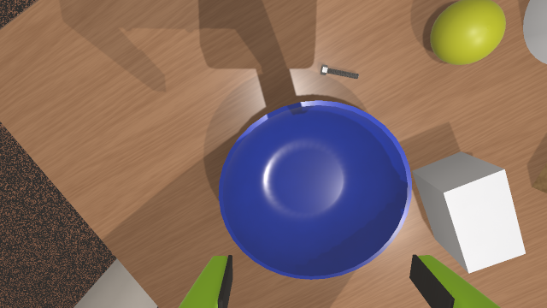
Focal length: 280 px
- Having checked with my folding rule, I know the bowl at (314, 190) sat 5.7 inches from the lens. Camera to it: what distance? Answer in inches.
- 5.7 inches.
